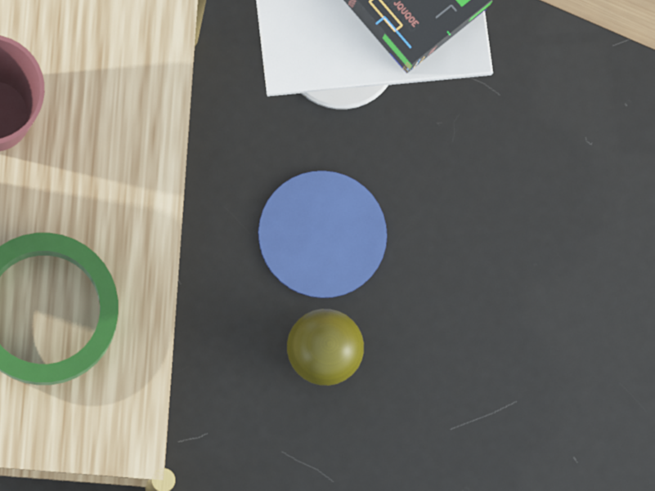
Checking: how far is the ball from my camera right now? Around 156 cm.
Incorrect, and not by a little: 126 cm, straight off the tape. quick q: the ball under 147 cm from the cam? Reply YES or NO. YES
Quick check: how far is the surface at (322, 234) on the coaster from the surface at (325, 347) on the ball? I get 8 cm.
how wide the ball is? 4 cm wide.
